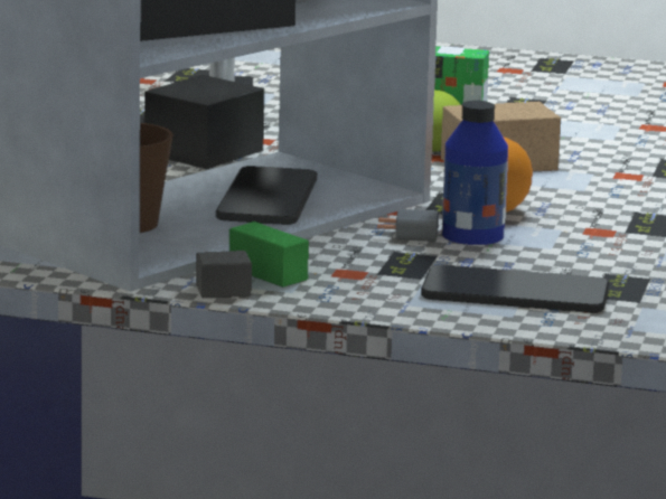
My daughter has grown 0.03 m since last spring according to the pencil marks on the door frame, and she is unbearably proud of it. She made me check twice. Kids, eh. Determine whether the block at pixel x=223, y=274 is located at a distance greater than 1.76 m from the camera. yes
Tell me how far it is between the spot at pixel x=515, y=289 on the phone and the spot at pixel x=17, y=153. Looks like 0.45 m.
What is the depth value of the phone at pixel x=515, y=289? Its depth is about 2.17 m.
